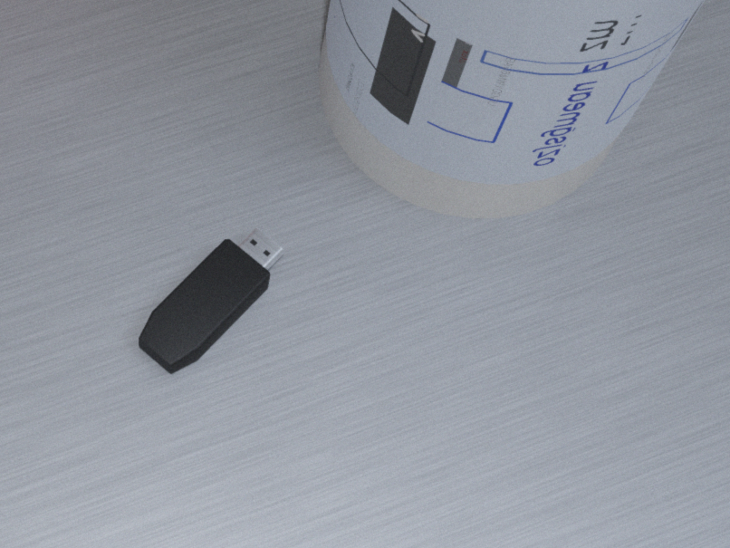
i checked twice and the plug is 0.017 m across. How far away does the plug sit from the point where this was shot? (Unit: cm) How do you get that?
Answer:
Actual size ≈ 1.7 cm (your figure)
Edge pixels: (188, 275), (235, 321)
Size in the image = sqrt((235 - 188)^2 + (321 - 275)^2) = 66 px
Focal length ≈ 1270 px
Distance = focal length * actual size / size in the image = 1270 * 1.7 / 66 = 32.7 cm
